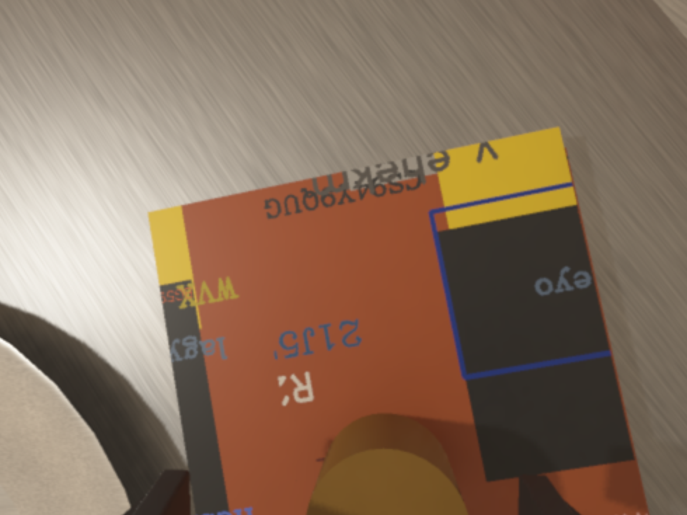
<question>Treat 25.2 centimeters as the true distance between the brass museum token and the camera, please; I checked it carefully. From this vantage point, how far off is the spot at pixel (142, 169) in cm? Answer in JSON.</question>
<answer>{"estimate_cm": 21.3}</answer>
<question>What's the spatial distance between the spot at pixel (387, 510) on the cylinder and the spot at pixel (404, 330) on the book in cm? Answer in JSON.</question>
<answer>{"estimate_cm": 6}</answer>
